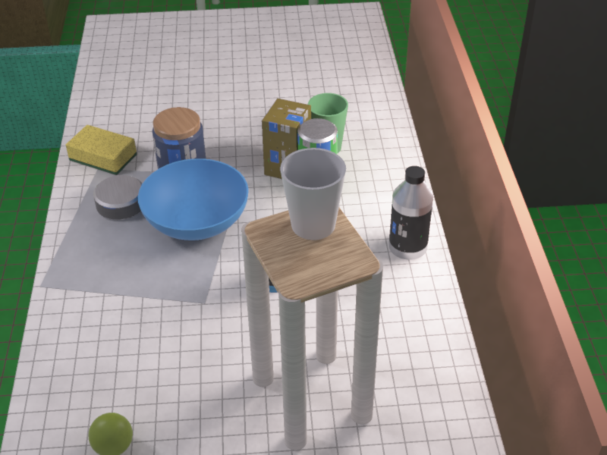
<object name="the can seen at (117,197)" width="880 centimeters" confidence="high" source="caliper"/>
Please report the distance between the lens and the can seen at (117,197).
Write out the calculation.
880 centimeters can't be right, so I'll go by the picture.
Real span ≈ 7.2 cm
Edge pixels: (94, 197), (137, 197)
Span in the image = 137 - 94 = 43 px
Focal length ≈ 910 px
Depth = focal length × real span / span in the image = 910 × 7.2 / 43 = 152.4 cm
